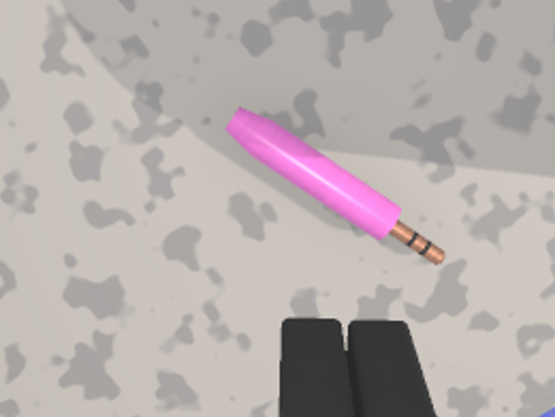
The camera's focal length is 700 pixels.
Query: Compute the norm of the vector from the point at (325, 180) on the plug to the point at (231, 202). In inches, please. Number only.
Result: 0.9
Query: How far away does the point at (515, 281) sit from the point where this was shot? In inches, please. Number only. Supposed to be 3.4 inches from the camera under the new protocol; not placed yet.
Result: 6.1
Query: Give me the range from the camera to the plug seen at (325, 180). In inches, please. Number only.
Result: 5.5
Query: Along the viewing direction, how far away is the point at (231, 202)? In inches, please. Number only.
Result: 5.9
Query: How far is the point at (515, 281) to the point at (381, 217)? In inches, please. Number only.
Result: 1.4
